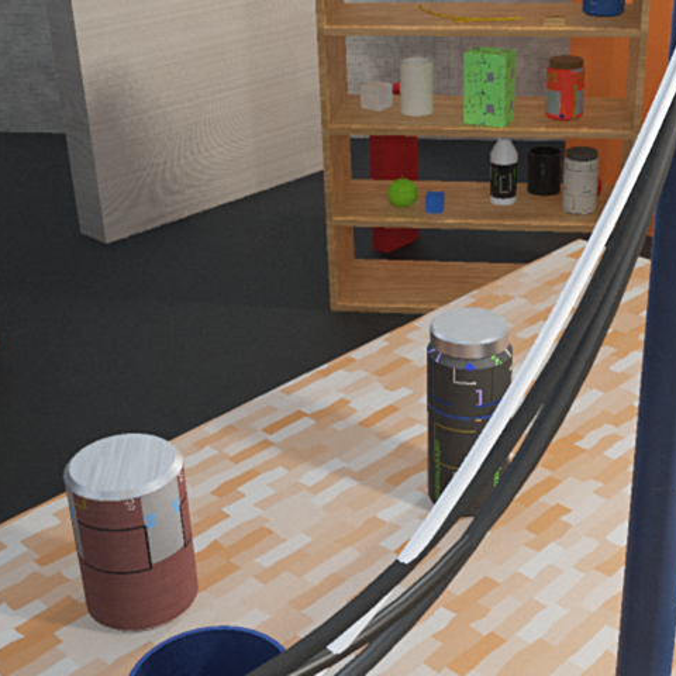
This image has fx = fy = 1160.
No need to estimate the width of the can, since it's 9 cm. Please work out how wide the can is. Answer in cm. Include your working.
Actual size ~ 9.0 cm (from the question)
There's nothing to calculate: the width is 9.0 cm.
